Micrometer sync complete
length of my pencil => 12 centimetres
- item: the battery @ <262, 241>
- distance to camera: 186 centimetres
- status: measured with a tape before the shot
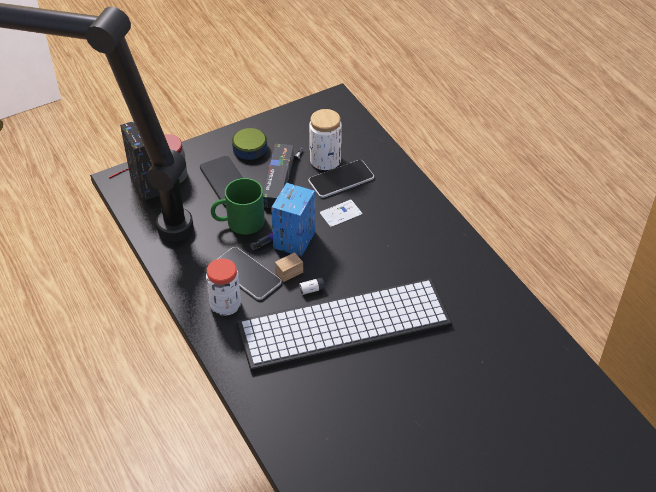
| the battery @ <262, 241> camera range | 186 centimetres |
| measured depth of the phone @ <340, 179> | 198 centimetres |
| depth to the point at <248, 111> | 323 centimetres |
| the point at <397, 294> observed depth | 178 centimetres |
